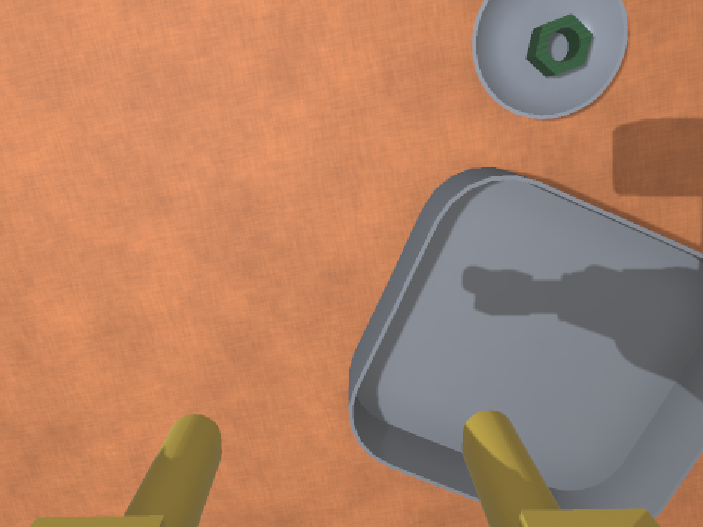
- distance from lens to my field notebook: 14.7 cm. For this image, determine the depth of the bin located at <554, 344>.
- 45.3 cm from the camera.
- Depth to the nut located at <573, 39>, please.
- Close to 36.3 cm.
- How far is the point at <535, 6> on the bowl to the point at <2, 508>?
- Straight line: 69.3 cm.
